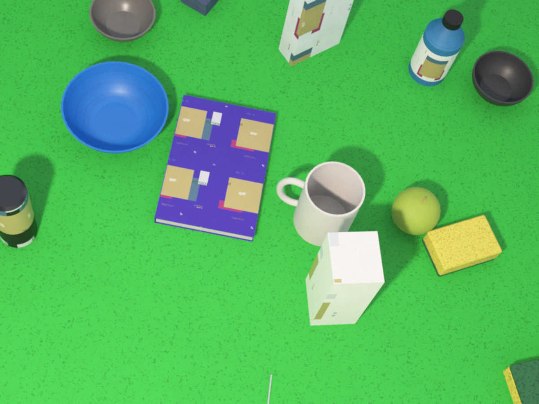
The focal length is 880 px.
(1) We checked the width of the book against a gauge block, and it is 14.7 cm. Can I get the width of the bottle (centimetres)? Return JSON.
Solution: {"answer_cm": 6.2}
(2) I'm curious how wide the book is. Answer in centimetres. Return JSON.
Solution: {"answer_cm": 14.7}
